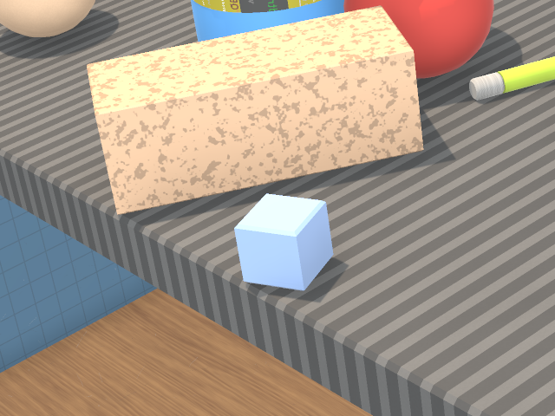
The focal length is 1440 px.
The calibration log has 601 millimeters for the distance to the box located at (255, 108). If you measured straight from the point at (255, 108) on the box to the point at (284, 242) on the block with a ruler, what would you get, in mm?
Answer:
89 millimeters
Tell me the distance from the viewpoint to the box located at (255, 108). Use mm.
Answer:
601 millimeters
